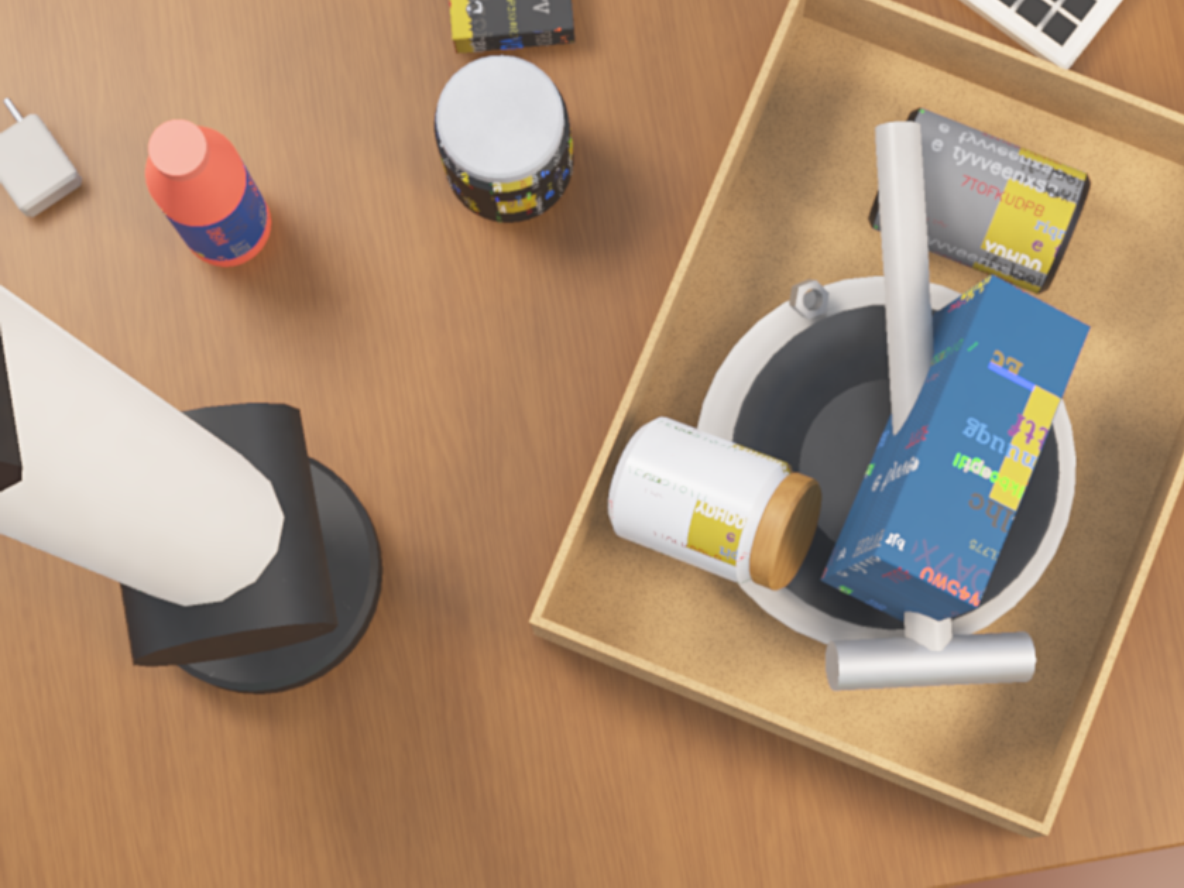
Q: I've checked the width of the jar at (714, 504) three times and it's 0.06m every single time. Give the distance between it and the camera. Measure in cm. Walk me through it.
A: Physical span = 6.0 cm (as stated)
Edges: (692, 563), (736, 444)
Span in pixels = √((736 - 692)² + (563 - 444)²) = 127 px
Focal length ≈ 2820 px
Distance from the camera = focal length × physical span / span in pixels = 2820 × 6.0 / 127 = 133.2 cm
